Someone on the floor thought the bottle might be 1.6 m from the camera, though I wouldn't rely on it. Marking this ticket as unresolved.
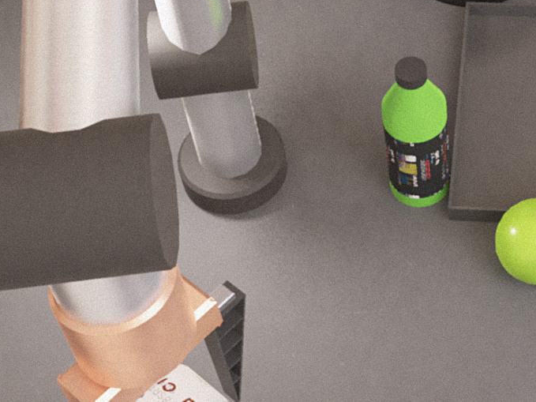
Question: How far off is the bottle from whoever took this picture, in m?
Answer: Along the camera's viewing axis, the bottle is 1.34 m out.

